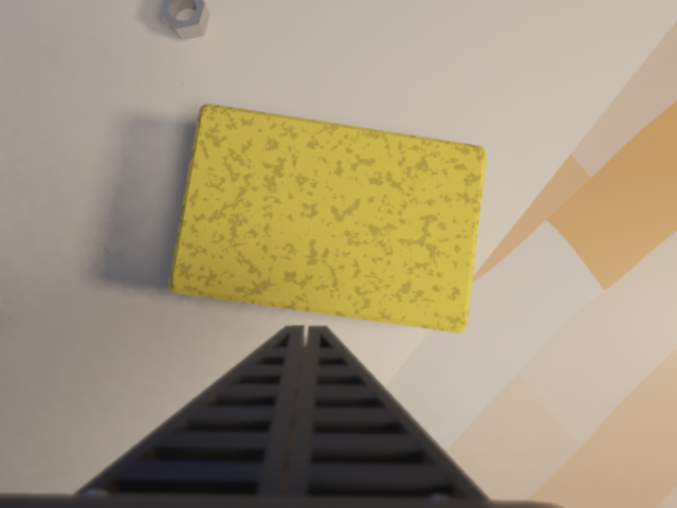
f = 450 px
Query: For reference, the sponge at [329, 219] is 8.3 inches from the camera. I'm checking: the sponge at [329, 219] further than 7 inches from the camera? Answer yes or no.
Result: yes
